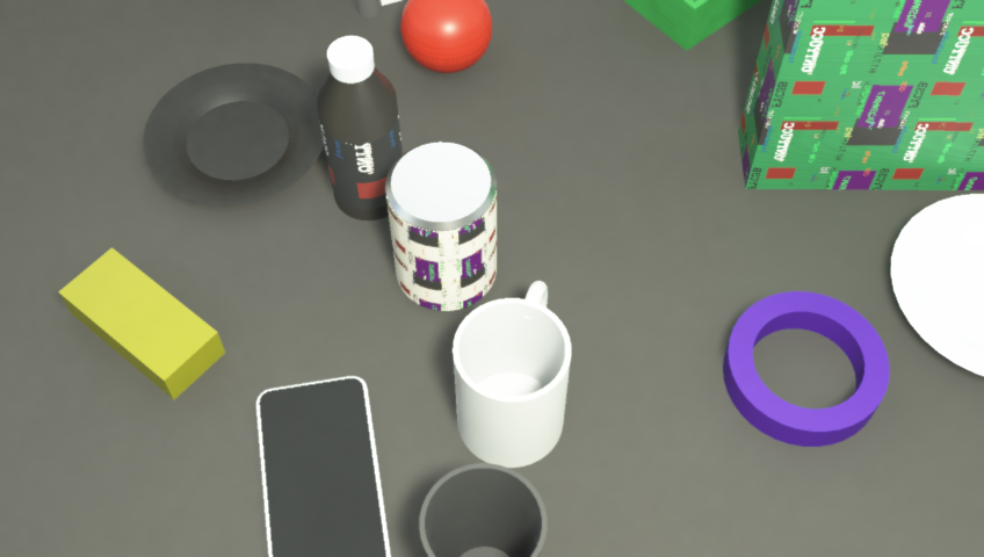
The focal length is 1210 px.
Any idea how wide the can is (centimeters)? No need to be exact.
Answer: Maybe 7 cm.
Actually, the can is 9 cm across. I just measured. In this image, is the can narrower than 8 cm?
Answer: No
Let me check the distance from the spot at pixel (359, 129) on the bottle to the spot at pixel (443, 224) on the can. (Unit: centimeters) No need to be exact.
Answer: 13 cm
